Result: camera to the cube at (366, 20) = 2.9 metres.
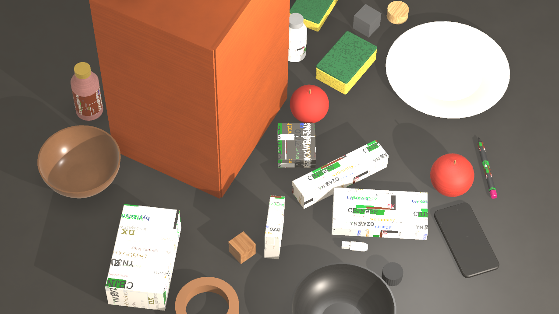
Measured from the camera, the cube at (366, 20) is 2.9 metres away.
